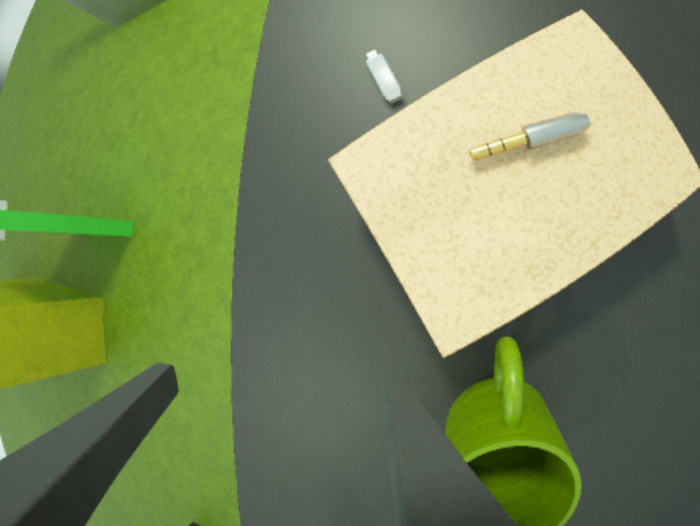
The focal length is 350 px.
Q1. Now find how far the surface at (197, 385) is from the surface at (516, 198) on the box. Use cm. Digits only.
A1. 128.3

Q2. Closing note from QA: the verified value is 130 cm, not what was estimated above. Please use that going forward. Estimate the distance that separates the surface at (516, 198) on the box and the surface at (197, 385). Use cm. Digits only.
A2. 130

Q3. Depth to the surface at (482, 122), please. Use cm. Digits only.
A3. 16.5

